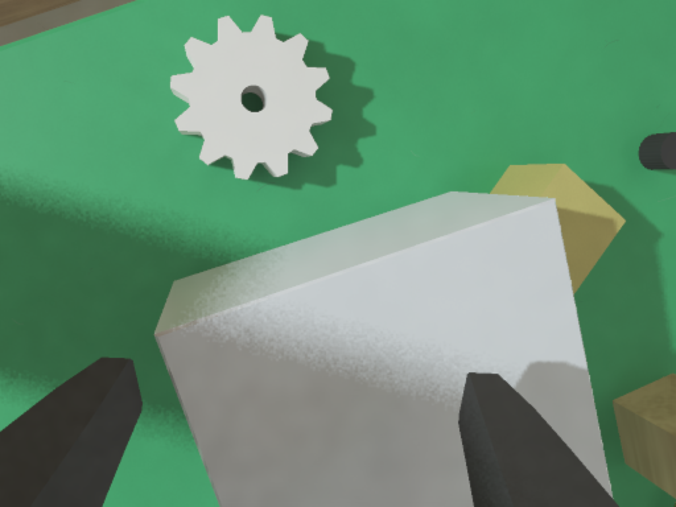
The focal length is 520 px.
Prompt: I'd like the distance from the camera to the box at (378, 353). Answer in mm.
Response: 144 mm

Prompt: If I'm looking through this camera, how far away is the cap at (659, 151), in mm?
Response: 223 mm

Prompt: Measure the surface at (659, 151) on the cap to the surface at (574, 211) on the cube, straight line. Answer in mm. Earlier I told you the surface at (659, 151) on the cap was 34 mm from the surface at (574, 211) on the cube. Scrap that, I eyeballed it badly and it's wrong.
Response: 68 mm

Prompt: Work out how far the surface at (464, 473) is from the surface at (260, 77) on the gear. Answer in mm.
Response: 143 mm

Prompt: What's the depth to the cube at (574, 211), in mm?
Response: 191 mm

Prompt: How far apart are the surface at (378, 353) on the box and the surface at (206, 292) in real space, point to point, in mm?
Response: 56 mm

